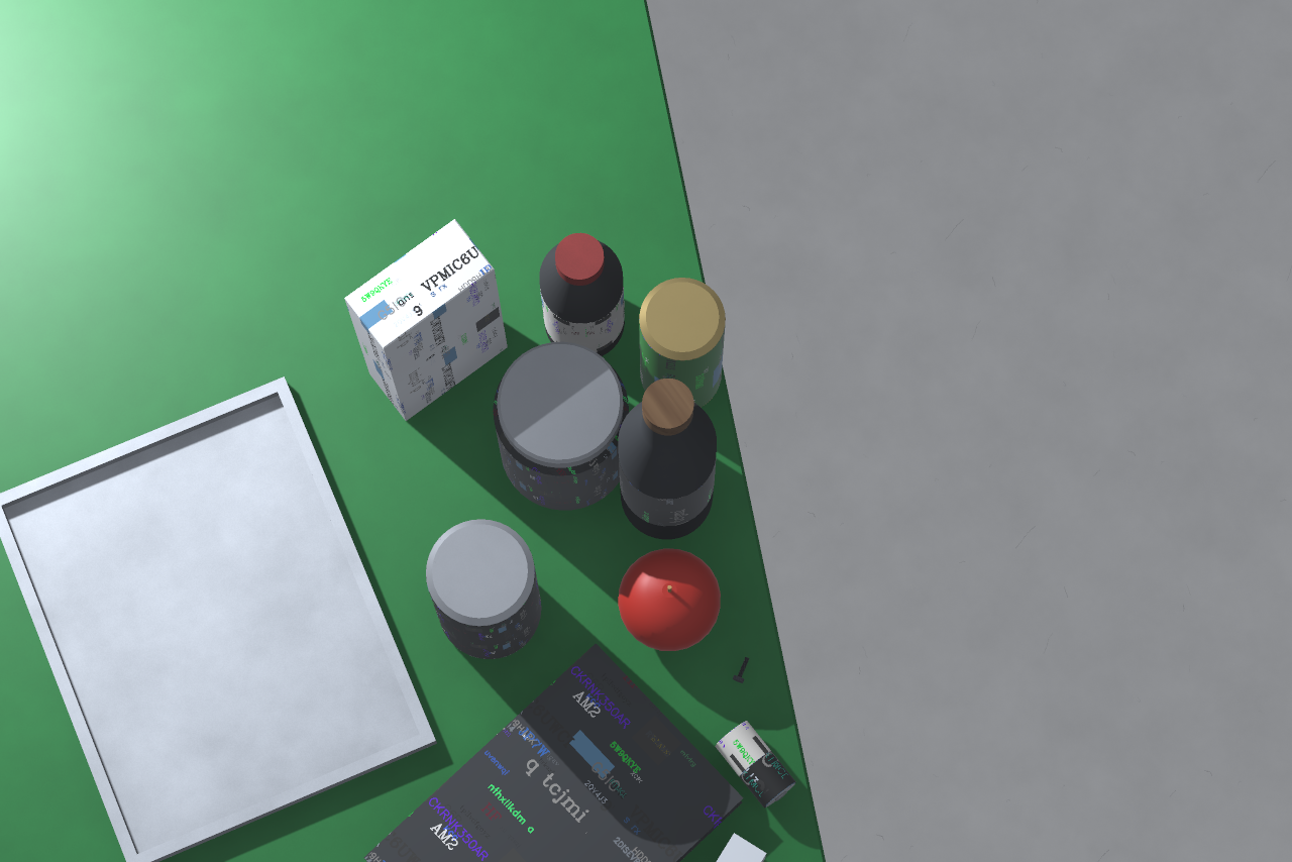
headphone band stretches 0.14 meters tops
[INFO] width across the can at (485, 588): 0.06 meters
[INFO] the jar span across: 0.08 meters
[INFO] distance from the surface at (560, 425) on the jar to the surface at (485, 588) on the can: 0.11 meters
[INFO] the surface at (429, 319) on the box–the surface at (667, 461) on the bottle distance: 0.17 meters
